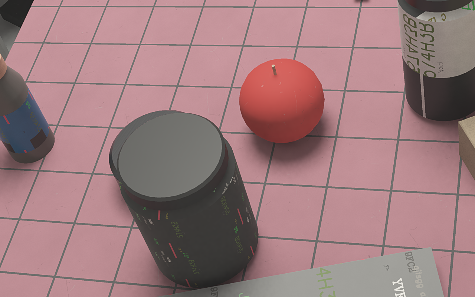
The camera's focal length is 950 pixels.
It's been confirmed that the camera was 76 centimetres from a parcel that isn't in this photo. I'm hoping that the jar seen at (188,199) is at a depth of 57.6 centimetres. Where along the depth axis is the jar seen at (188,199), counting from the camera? about 64.7 centimetres
